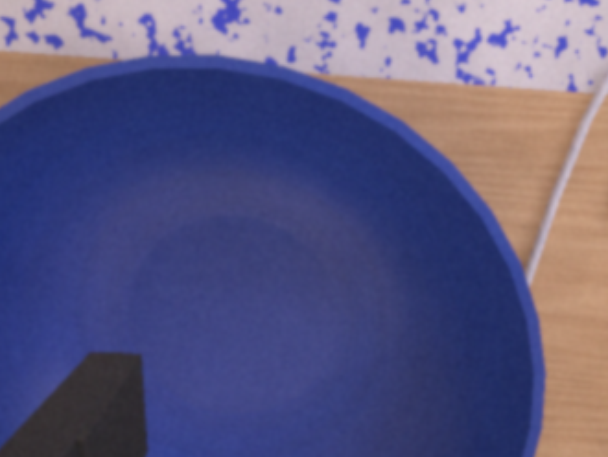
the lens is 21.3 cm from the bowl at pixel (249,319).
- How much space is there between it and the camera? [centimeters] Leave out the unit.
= 21.3
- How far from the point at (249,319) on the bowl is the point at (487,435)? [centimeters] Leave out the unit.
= 8.8
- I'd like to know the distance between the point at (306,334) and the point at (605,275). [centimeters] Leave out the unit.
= 11.1
